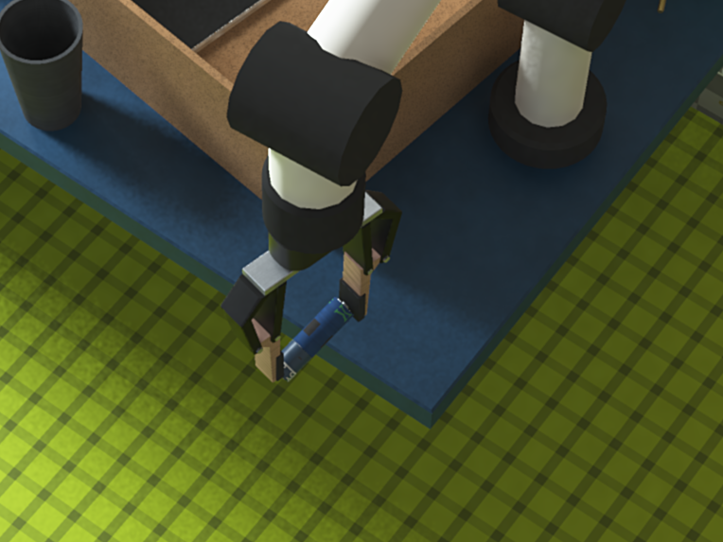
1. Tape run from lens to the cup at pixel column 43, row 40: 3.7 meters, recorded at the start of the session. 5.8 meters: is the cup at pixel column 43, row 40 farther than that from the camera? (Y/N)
N
